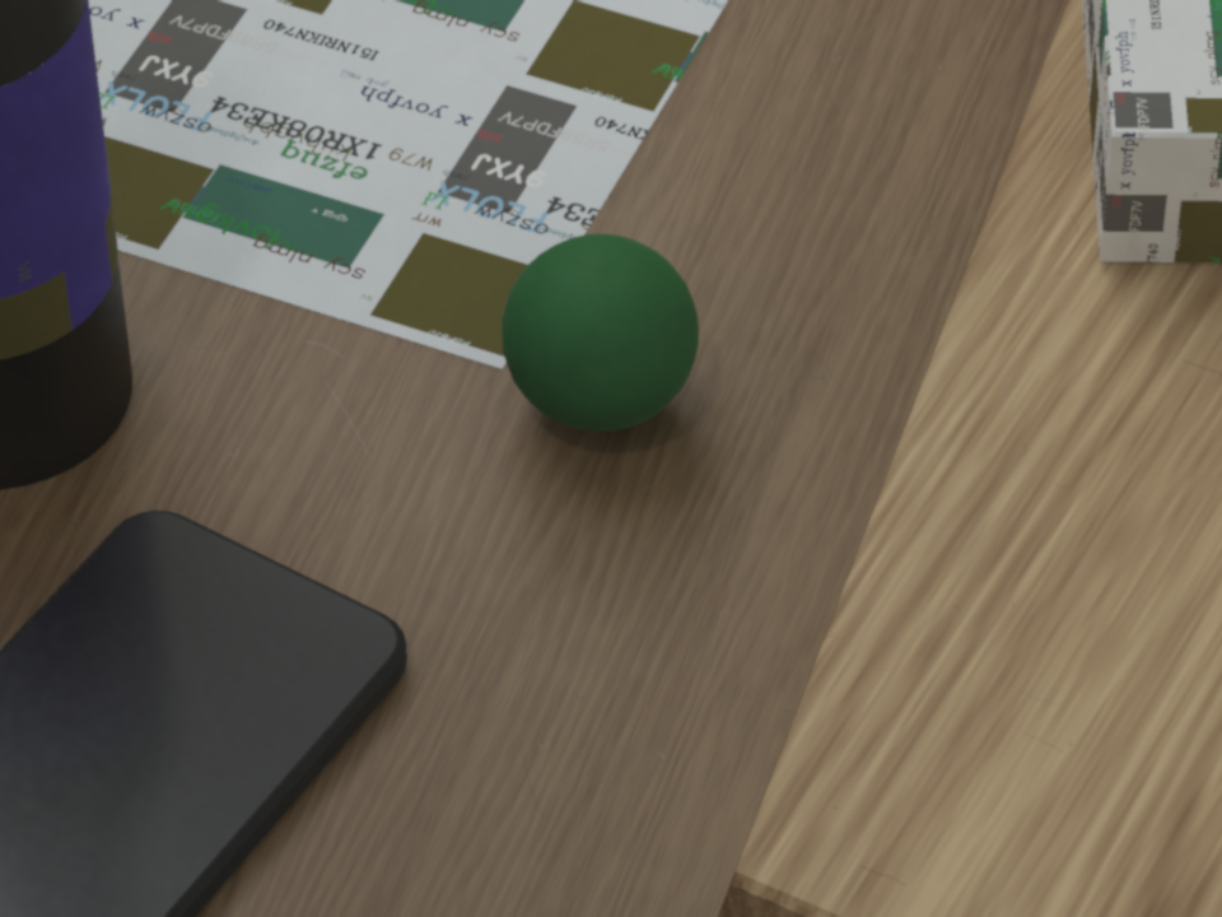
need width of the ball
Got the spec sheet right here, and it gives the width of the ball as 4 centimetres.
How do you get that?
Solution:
Actual span ≈ 4.0 cm (from the question)
There's nothing to calculate: the width is 4.0 cm.
